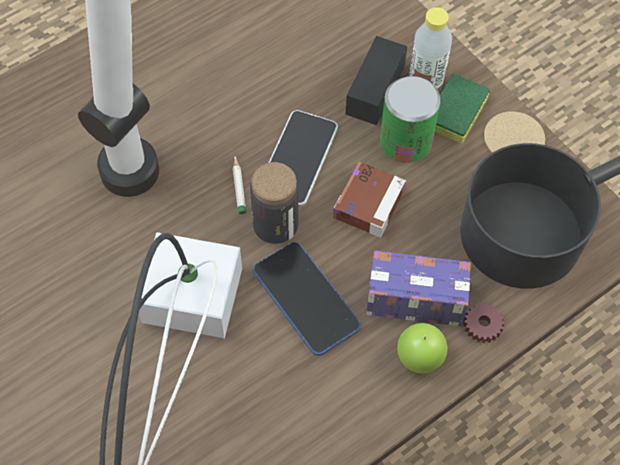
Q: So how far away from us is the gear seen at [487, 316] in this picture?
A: 1.4 m
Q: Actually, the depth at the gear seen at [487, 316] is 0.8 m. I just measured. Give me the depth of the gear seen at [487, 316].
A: 0.8 m
